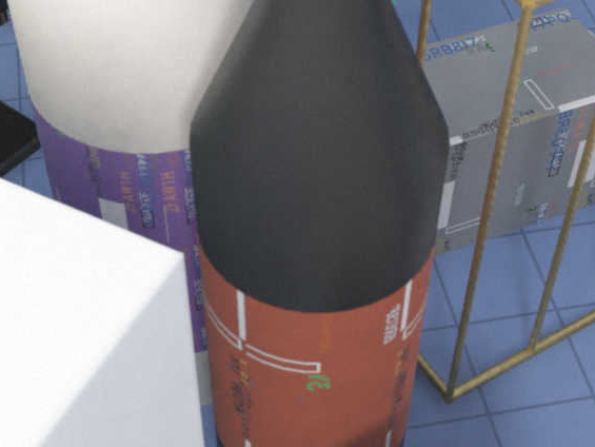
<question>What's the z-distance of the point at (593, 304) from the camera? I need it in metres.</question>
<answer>0.516</answer>
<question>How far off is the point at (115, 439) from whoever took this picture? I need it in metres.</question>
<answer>0.174</answer>
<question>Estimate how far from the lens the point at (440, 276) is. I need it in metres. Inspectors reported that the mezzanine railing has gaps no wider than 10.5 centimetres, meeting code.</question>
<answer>0.526</answer>
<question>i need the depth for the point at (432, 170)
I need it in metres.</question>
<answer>0.308</answer>
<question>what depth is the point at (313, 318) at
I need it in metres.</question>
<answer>0.327</answer>
